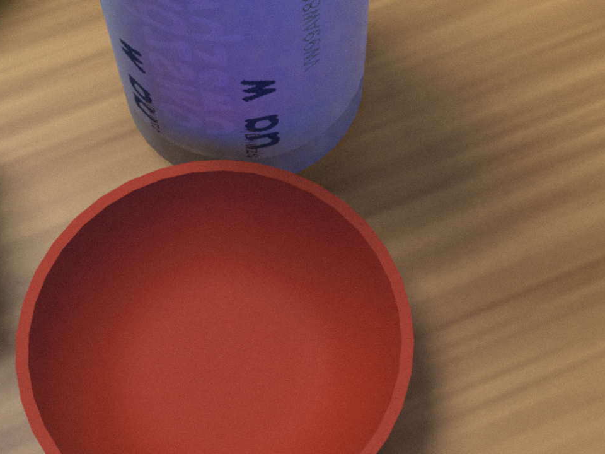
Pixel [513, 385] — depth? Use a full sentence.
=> Measured from the camera, pixel [513, 385] is 34.2 centimeters away.
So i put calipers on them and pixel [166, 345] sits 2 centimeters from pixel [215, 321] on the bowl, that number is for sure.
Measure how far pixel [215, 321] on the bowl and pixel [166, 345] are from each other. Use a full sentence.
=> A straight line from pixel [215, 321] on the bowl to pixel [166, 345] would be 2 centimeters long.
